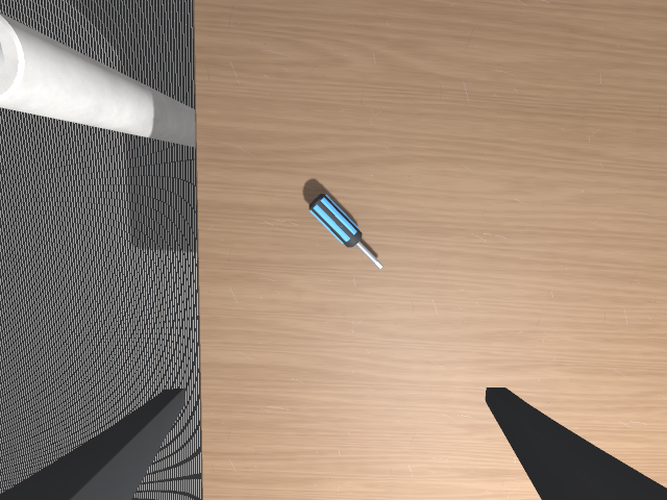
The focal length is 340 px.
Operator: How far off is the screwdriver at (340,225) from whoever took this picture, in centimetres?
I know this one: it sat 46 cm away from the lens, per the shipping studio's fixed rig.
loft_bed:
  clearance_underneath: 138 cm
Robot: 46 centimeters
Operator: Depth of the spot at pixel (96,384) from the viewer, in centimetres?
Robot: 159 centimeters
